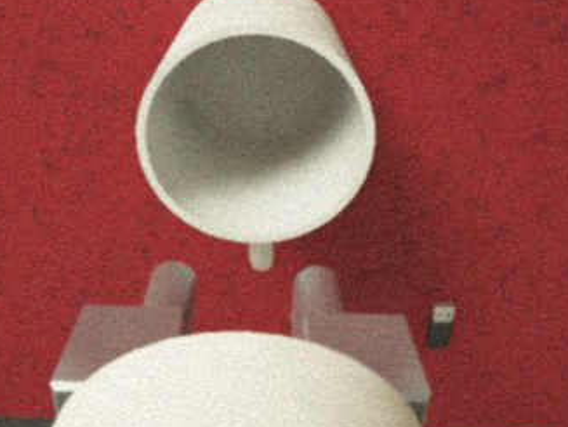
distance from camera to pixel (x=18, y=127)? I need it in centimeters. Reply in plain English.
The camera is 29.2 cm from pixel (x=18, y=127).
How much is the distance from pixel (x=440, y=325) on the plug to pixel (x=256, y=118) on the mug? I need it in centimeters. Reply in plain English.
It comes to 17.7 cm.
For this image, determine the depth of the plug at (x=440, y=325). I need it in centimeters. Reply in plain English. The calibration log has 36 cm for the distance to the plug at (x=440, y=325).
The depth is 36 cm.
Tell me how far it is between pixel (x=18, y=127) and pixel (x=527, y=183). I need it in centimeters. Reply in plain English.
I get 28.2 cm.
